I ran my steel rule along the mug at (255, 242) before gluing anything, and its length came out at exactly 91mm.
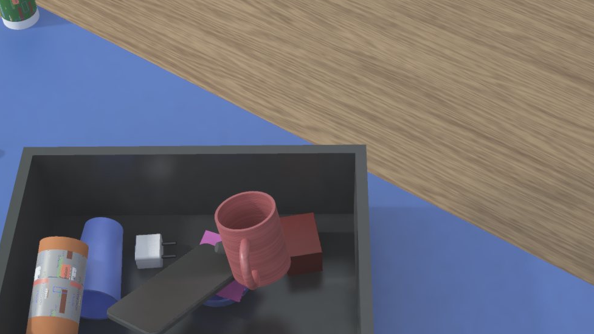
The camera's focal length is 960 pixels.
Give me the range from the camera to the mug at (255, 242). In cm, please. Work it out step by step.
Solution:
True size ≈ 9.1 cm (your figure)
Edges: (239, 193), (269, 284)
Size in pixels = √((269 − 239)² + (284 − 193)²) = 96 px
Distance from the camera = focal length × true size / size in pixels = 960 × 9.1 / 96 = 91.0 cm
